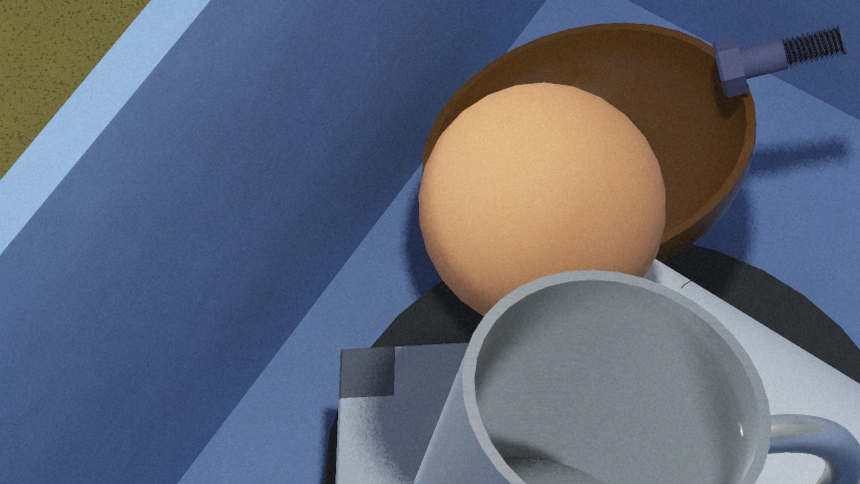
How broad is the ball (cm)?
6.5cm

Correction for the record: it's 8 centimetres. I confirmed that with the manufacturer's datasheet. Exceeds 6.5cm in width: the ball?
yes

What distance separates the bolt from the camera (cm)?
123.1cm

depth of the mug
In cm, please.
108.3cm

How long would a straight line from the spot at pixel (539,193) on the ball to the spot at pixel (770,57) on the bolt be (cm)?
21.4cm

